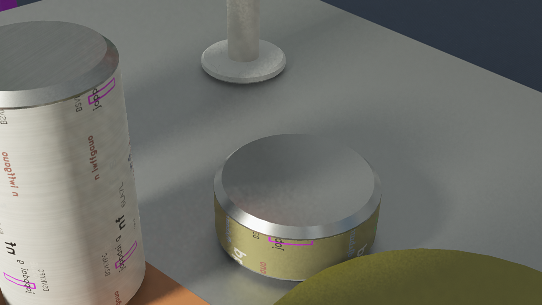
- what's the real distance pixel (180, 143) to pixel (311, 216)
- 5.4 inches
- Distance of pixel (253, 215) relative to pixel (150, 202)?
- 3.4 inches
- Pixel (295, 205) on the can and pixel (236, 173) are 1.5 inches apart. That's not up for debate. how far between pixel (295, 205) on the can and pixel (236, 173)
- 1.5 inches
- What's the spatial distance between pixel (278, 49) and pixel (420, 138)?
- 5.5 inches
